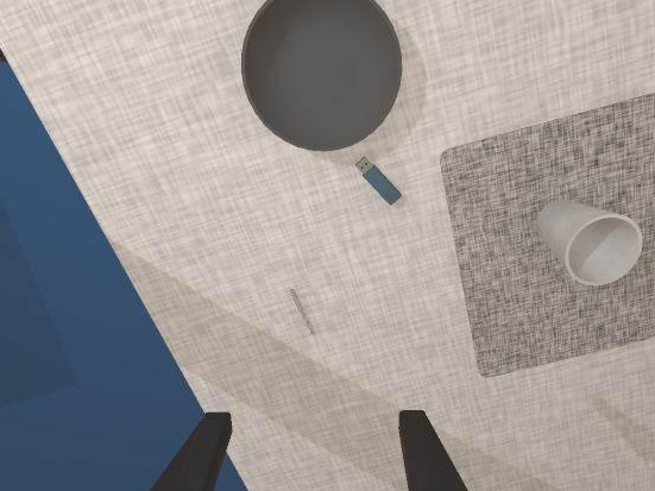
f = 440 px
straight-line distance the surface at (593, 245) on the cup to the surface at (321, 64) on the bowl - 0.3 m
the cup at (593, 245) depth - 0.41 m
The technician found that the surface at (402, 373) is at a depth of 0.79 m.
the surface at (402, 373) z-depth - 0.79 m
